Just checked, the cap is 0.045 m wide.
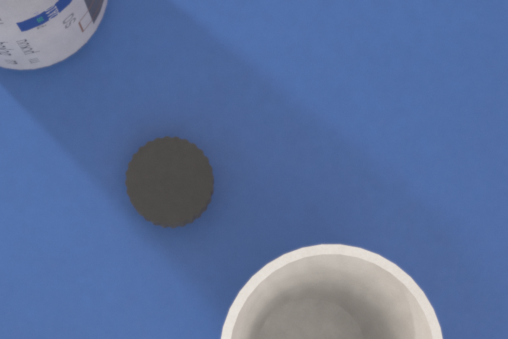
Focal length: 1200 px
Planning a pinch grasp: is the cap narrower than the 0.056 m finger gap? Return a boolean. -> True
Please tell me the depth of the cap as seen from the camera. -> Approx. 0.608 m.
